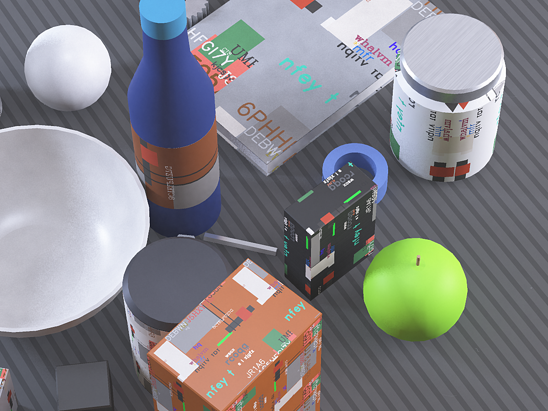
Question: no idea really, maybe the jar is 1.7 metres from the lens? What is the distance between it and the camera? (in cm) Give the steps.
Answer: Real span ~ 7.9 cm
Edges: (392, 93), (501, 101)
Span in the image = sqrt((501 - 392)**2 + (101 - 93)**2) = 109 px
Focal length ~ 1760 px
Distance = focal length * real span / span in the image = 1760 * 7.9 / 109 = 127.6 cm
